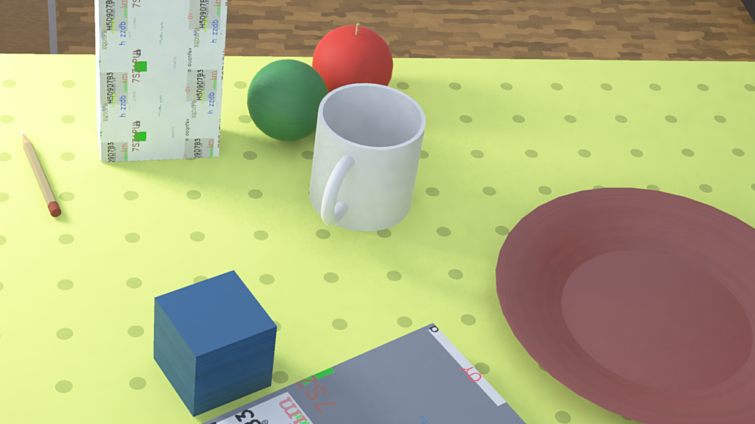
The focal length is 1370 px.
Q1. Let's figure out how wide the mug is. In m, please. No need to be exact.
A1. roughly 0.08 metres

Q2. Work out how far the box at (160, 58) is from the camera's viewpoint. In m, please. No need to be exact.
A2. roughly 1.03 metres

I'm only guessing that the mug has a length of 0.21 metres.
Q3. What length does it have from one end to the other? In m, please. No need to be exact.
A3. roughly 0.11 metres

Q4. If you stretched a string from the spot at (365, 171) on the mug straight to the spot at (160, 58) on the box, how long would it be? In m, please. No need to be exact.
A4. roughly 0.18 metres

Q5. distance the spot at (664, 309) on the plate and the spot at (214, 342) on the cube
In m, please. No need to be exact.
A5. roughly 0.35 metres

